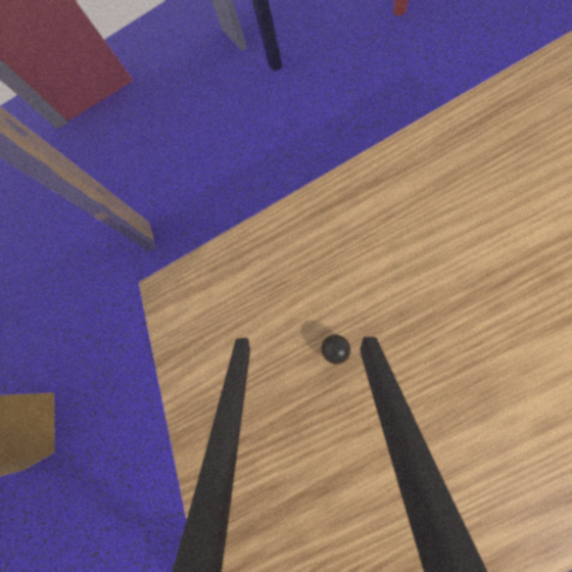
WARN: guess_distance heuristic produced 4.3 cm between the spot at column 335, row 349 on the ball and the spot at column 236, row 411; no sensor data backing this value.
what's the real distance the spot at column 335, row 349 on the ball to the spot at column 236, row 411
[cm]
The Euclidean distance from the spot at column 335, row 349 on the ball to the spot at column 236, row 411 measures 22.2 cm.

